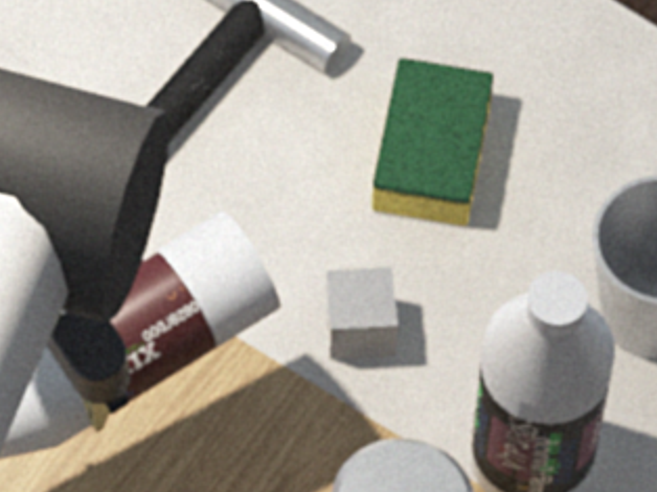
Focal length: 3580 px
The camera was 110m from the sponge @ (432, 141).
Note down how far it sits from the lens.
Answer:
110m can't be right. It looks like about 2.01m.
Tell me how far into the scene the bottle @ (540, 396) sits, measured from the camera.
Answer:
~1.82m.
